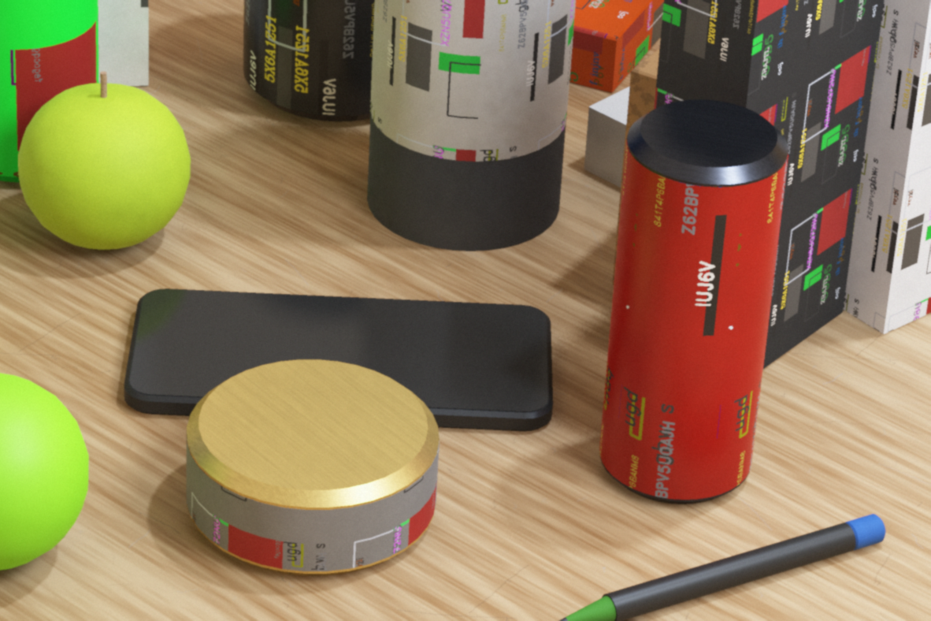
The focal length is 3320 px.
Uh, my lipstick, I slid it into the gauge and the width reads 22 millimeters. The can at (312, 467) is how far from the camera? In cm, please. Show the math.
True size ≈ 8.4 cm
Edge pixels: (186, 465), (437, 470)
Size in pixels = √((437 − 186)² + (470 − 465)²) = 251 px
Depth = focal length × true size / size in pixels = 3320 × 8.4 / 251 = 111.1 cm
